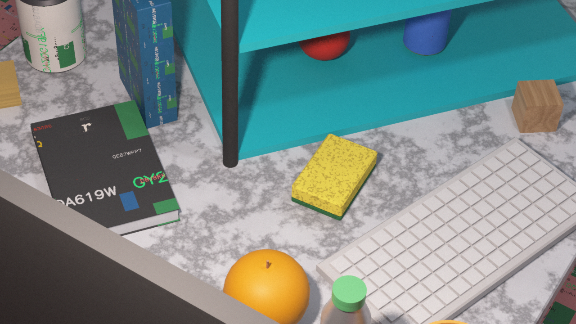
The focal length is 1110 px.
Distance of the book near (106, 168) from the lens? 1200 mm.
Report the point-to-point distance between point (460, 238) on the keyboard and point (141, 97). 390 mm.
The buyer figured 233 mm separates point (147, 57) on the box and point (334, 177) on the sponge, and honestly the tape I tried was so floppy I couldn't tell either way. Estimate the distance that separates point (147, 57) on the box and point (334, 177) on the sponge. 240 mm.
